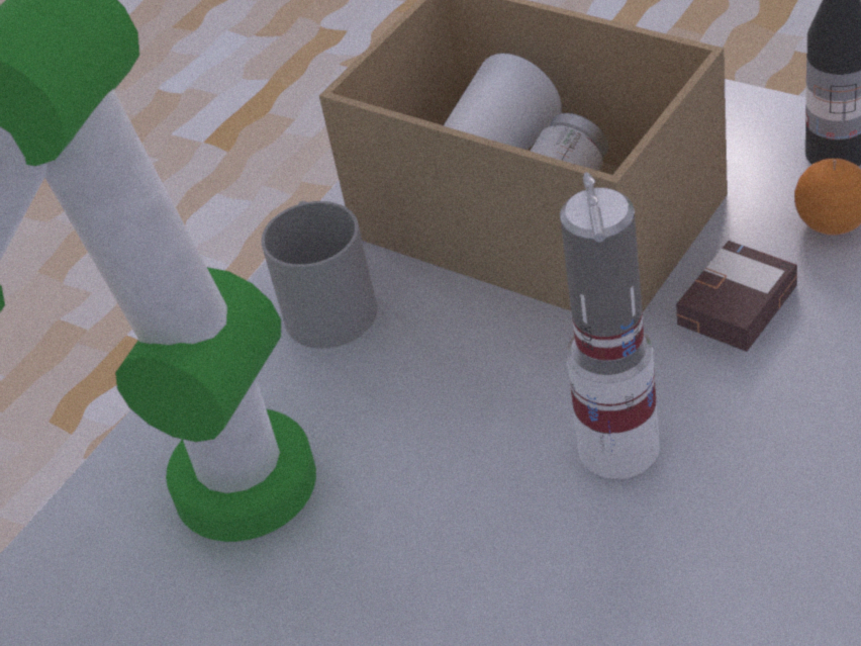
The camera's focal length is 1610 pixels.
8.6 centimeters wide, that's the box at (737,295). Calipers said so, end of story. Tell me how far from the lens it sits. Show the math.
Physical span ≈ 8.6 cm (your figure)
Edge pixels: (704, 270), (770, 320)
Span in pixels = √((770 − 704)² + (320 − 270)²) = 83 px
Distance = focal length × physical span / span in pixels = 1610 × 8.6 / 83 = 166.8 cm
